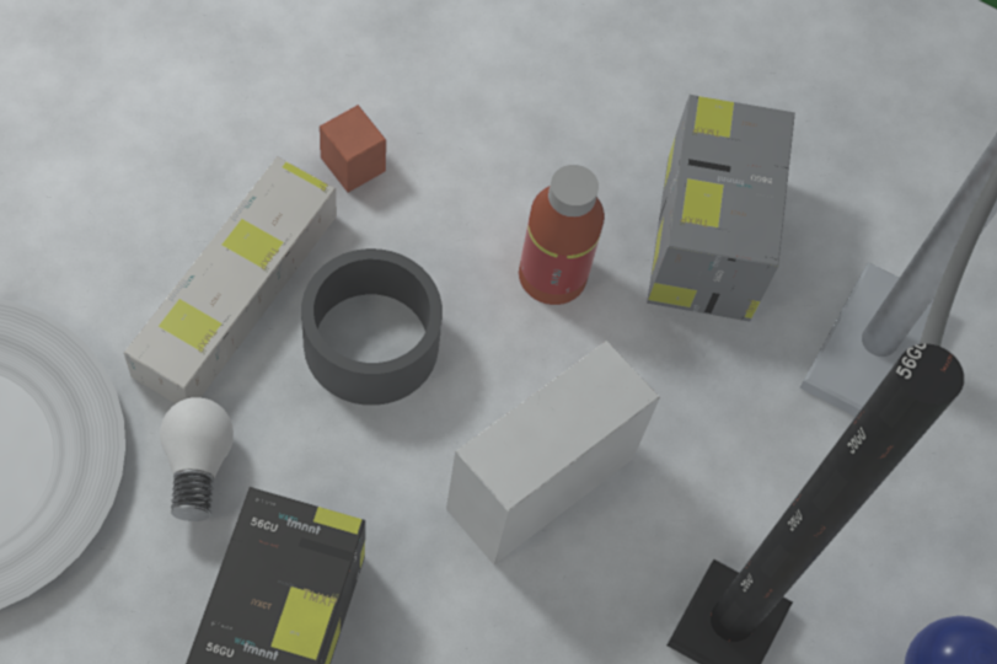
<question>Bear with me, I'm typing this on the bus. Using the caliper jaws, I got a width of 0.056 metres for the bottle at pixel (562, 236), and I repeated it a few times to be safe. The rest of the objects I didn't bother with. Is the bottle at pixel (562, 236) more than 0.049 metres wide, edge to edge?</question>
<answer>yep</answer>
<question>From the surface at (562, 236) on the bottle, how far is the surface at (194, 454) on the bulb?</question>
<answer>about 0.326 metres</answer>
